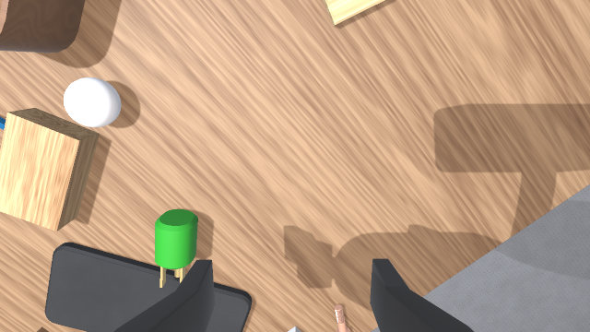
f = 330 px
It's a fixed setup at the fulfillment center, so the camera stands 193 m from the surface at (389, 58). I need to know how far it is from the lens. Roughly 193mm. The 193 m figure must have the wrong number or unit.
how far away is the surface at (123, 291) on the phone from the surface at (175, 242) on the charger 74mm
